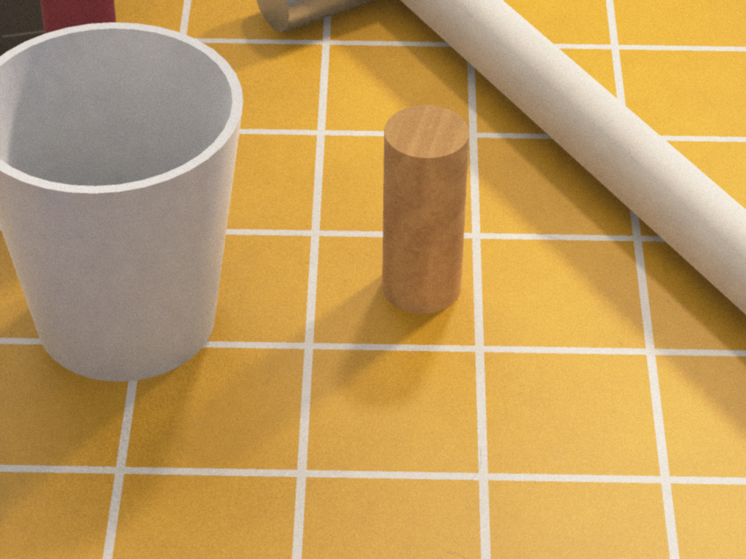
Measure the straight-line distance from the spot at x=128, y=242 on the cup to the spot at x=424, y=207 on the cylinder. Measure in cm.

9.4 cm.

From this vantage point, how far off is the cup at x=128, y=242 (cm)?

57.5 cm.

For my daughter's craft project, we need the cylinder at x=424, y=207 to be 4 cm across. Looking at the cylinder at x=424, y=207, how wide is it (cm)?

2.5 cm.

